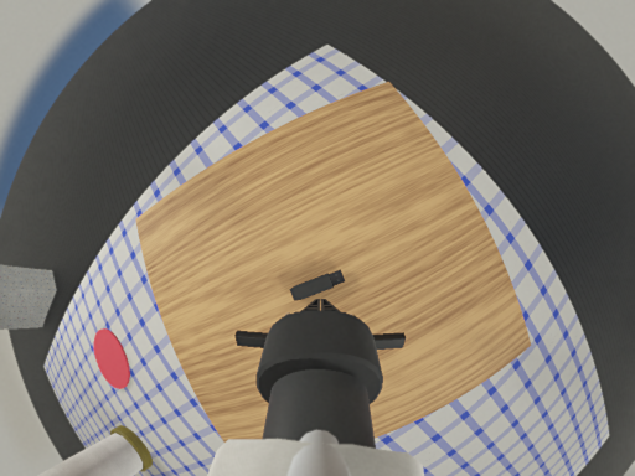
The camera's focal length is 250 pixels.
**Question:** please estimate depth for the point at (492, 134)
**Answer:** 35 inches

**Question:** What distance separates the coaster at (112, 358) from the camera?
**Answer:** 9.8 inches

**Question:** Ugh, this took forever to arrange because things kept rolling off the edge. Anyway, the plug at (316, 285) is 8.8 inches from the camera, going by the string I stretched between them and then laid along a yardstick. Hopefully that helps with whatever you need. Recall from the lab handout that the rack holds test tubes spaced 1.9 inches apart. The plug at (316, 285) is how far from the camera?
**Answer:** 8.8 inches

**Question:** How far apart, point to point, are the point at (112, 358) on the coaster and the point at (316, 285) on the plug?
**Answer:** 13.4 inches

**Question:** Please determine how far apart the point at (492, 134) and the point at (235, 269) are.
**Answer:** 49 inches

